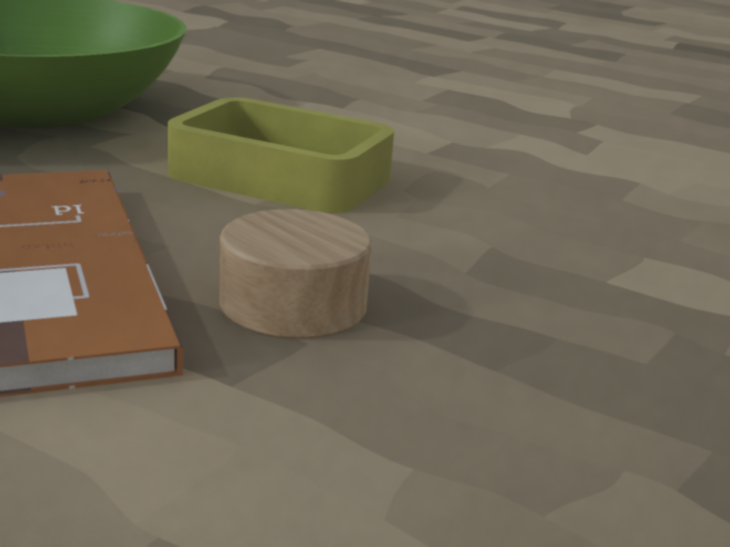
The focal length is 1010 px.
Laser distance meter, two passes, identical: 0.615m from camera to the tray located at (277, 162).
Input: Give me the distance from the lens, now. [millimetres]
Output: 615
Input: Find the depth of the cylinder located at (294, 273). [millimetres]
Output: 451
